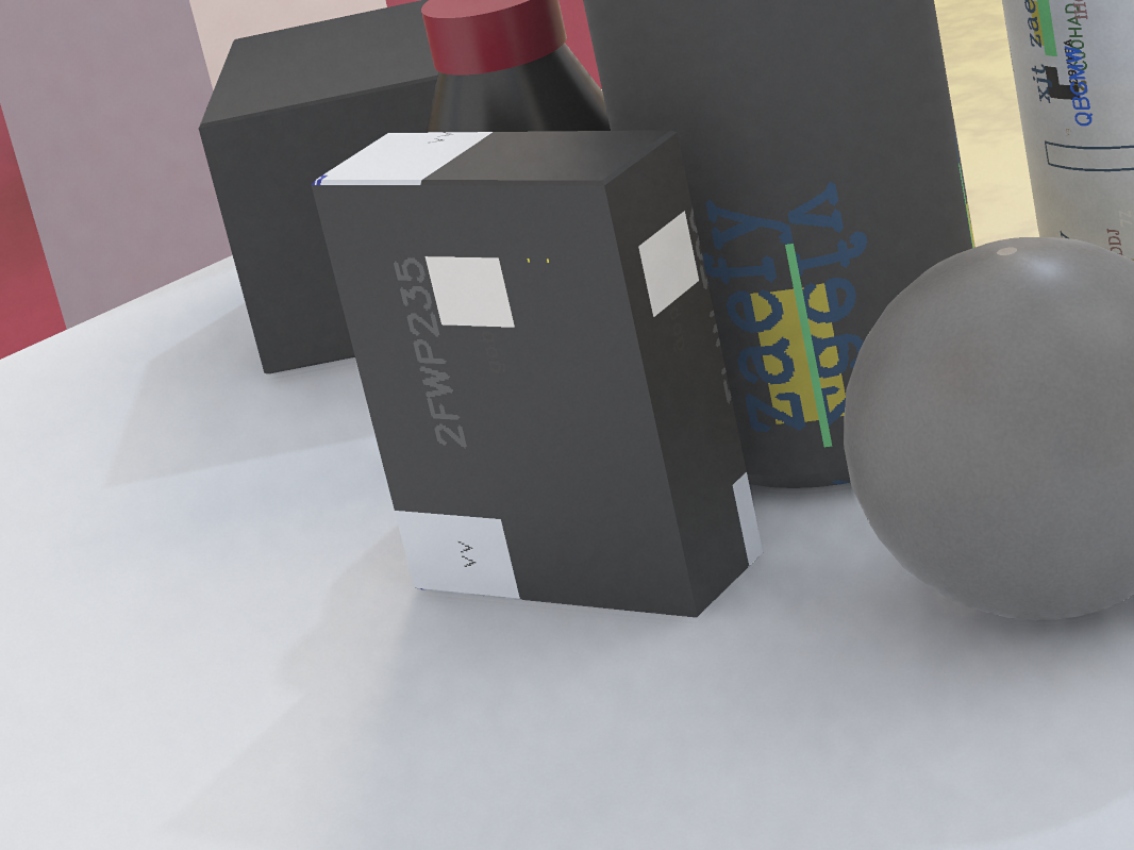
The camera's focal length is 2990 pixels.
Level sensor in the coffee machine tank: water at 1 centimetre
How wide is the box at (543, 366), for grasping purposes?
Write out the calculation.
Distance ≈ 60.9 cm
Endpoints: (369, 410), (718, 339)
Size in pixels = √((718 − 369)² + (410 − 339)²) = 356 px
True size = distance × size in pixels ÷ focal length = 60.9 × 356 ÷ 2990 = 7.3 cm
